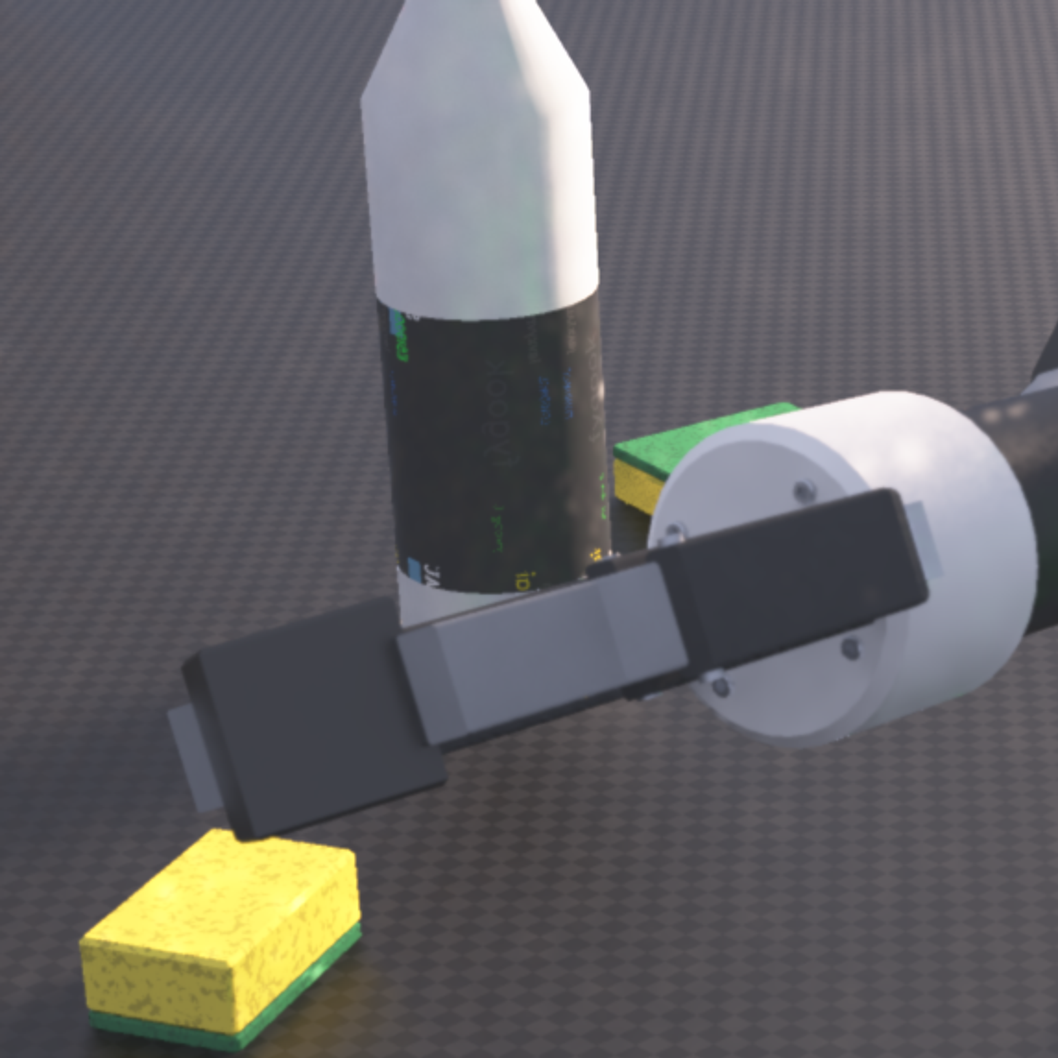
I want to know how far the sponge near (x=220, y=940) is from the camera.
I'd say 1.135 meters.
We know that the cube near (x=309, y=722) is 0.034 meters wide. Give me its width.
0.034 meters
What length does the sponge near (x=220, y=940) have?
It's 0.097 meters long.
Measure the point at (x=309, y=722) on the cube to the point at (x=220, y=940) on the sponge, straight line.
Straight line: 0.583 meters.
